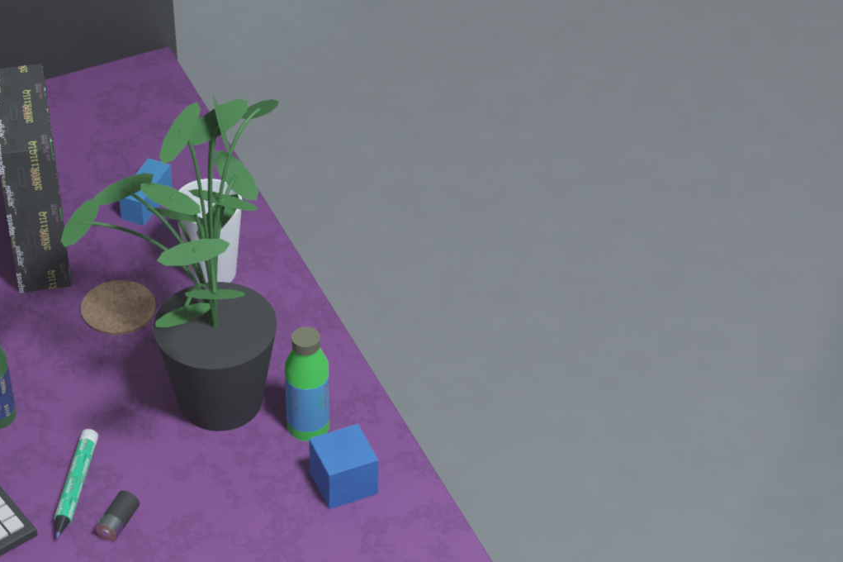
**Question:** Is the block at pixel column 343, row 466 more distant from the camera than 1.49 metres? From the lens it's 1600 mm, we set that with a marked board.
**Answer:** yes

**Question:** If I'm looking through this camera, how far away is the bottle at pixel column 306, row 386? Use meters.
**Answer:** The depth is 1.63 metres.

